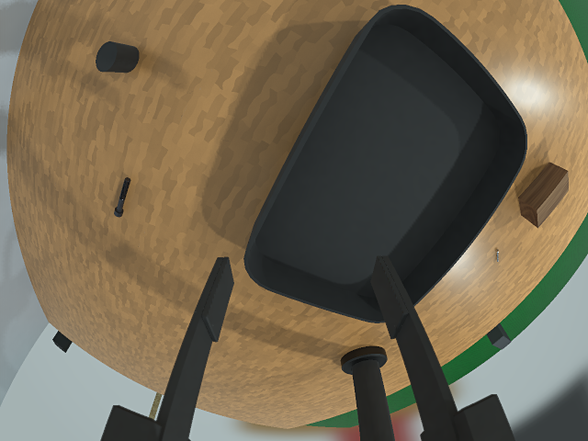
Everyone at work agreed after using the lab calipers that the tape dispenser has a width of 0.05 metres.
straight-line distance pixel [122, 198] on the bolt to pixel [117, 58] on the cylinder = 0.157 metres
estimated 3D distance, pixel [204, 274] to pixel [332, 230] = 0.171 metres
